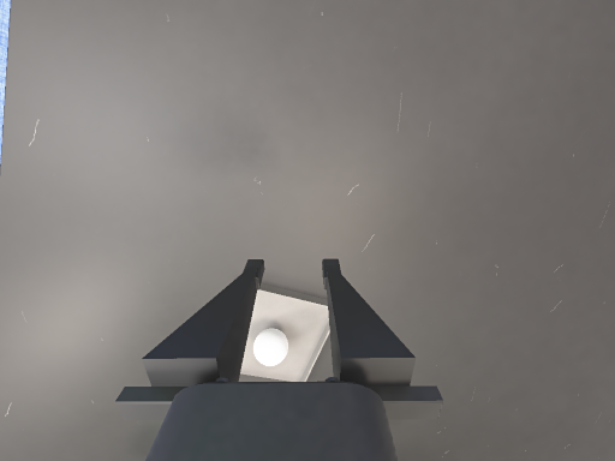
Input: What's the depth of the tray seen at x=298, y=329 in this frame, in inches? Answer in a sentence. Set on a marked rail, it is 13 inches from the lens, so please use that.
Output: The depth of the tray seen at x=298, y=329 is 13 inches.
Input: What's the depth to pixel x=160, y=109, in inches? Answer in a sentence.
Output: The camera sees pixel x=160, y=109 at a depth of 9.1 inches.
